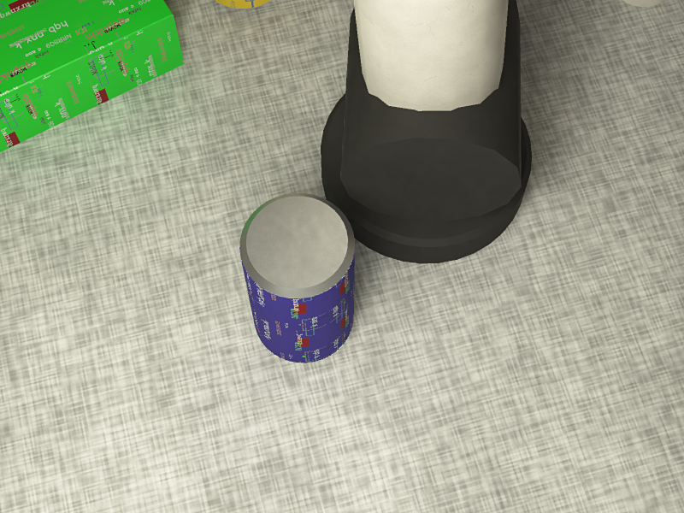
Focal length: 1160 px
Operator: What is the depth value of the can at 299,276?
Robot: 65 cm.
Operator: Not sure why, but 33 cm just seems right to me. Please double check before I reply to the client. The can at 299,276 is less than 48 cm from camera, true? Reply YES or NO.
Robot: NO.
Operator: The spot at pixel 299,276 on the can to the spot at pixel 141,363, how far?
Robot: 16 cm.
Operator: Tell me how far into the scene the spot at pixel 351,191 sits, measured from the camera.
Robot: 72 cm.
